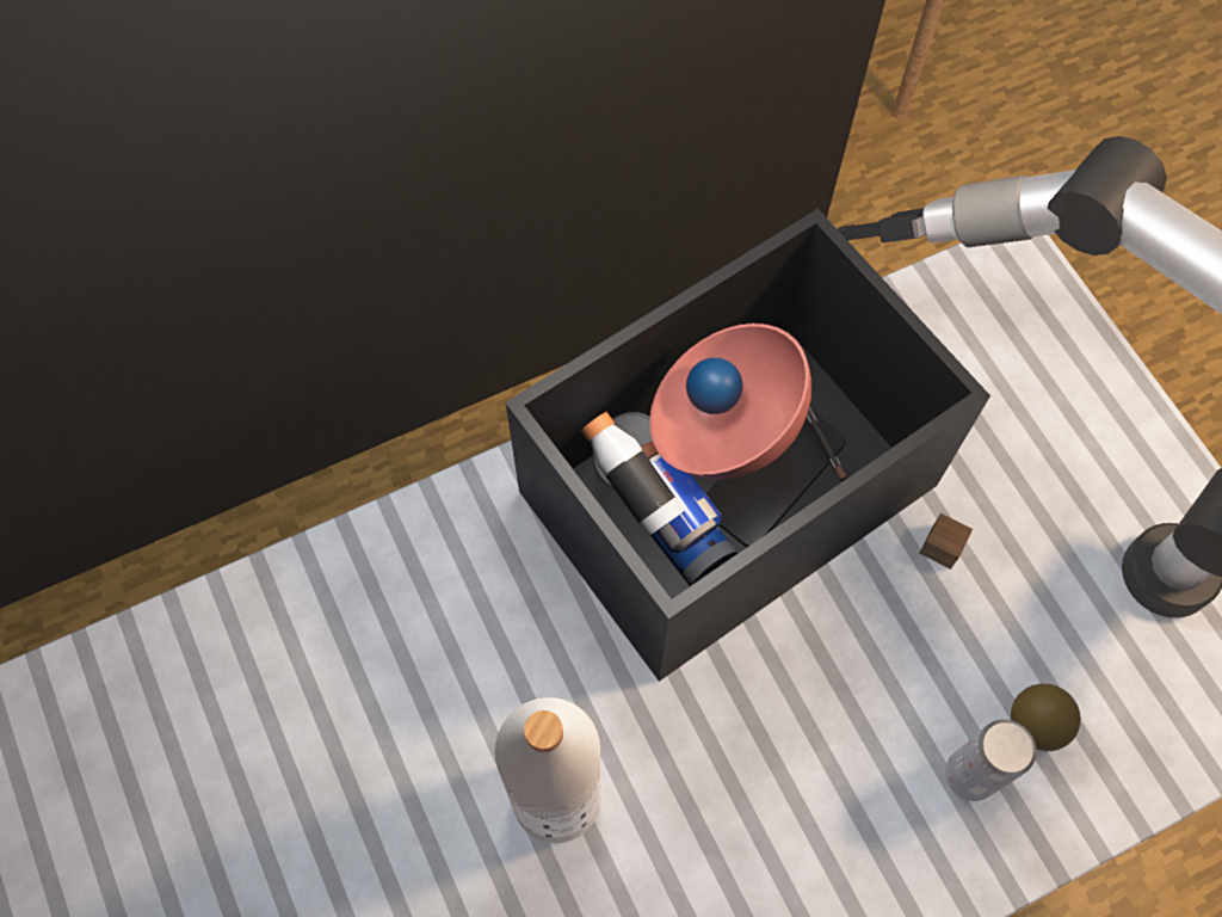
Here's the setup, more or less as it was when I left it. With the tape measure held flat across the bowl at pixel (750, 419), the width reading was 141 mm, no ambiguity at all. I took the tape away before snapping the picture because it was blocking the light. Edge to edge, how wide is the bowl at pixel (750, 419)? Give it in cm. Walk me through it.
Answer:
True size = 14.1 cm (your figure)
No estimate is needed, so the answer is 14.1 cm.
